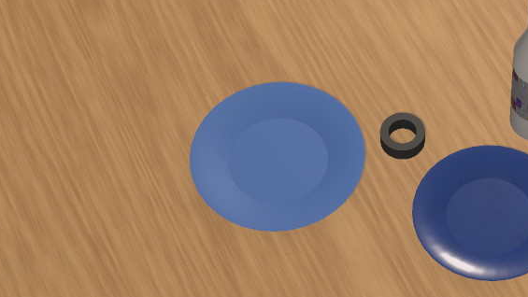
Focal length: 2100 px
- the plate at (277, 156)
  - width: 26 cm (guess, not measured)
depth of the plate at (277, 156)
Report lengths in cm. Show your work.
Actual size ≈ 19.7 cm
Edges: (190, 156), (364, 156)
Size in the image = 364 − 190 = 174 px
Depth = focal length × actual size ÷ size in the image = 2100 × 19.7 ÷ 174 = 237.8 cm
